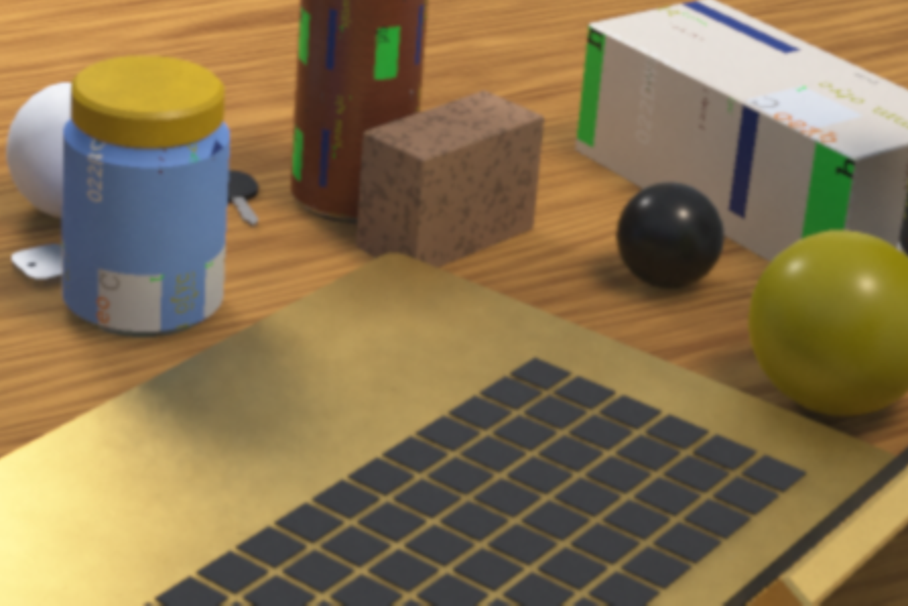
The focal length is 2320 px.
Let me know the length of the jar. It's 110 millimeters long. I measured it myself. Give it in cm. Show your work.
Physical size = 11.0 cm (your figure)
So the length is 11.0 cm.
